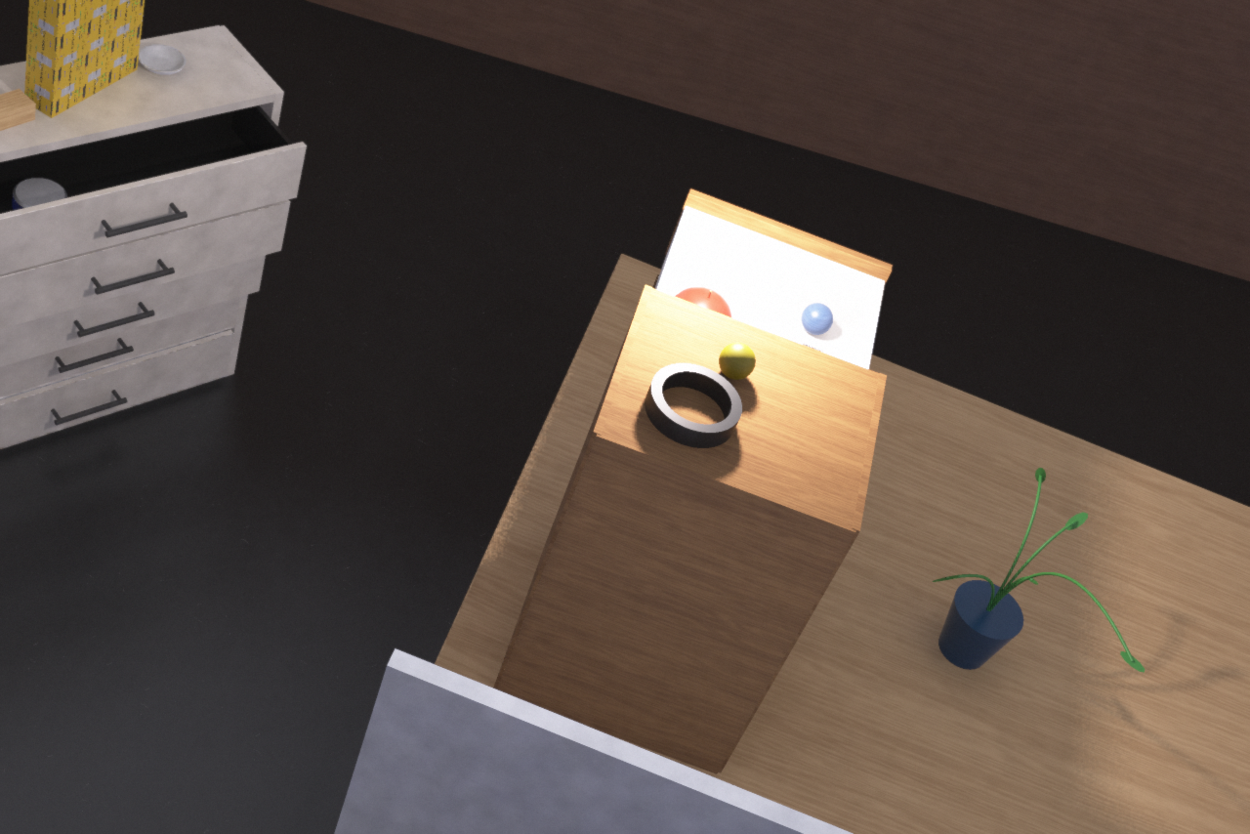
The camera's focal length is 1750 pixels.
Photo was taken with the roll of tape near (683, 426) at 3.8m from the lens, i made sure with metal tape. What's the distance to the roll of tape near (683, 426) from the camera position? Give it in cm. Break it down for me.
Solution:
Distance from the camera ≈ 380.0 cm (your figure)
So the depth is 380.0 cm.
